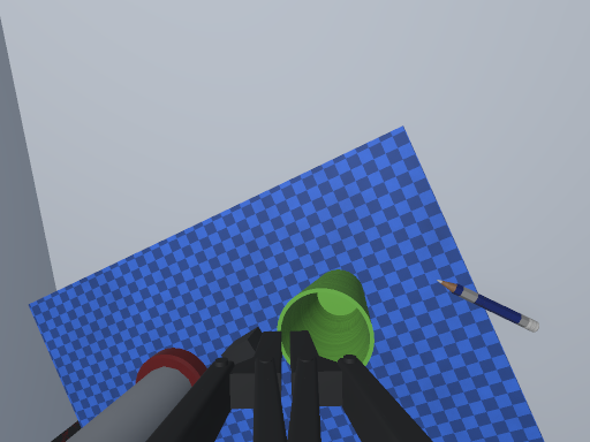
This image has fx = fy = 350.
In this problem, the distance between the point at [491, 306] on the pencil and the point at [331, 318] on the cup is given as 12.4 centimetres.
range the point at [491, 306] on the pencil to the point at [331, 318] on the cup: 12.4 centimetres
